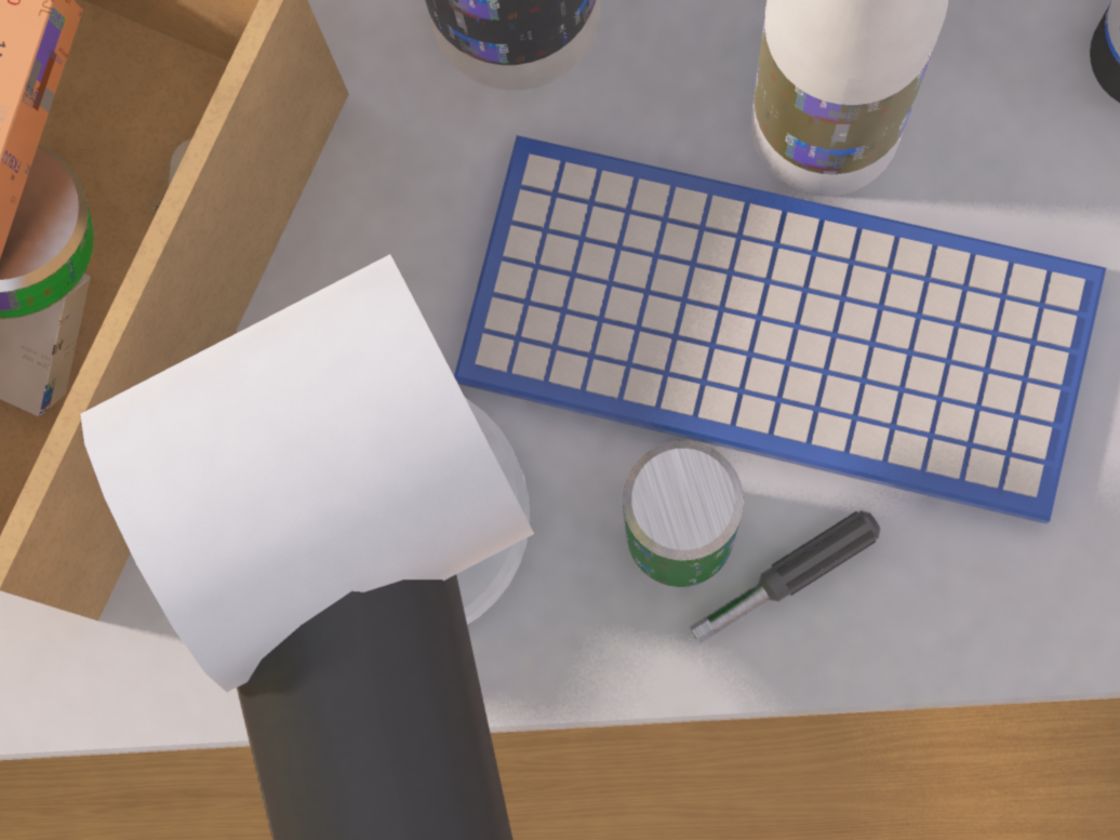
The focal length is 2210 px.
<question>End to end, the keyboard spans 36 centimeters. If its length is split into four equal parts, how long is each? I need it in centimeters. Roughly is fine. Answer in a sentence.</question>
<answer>That would be 9 centimeters.</answer>
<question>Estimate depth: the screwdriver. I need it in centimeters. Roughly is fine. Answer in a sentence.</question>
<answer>The depth is 129 centimeters.</answer>
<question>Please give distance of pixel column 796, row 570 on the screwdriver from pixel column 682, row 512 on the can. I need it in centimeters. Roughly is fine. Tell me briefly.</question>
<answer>Straight line: 16 centimeters.</answer>
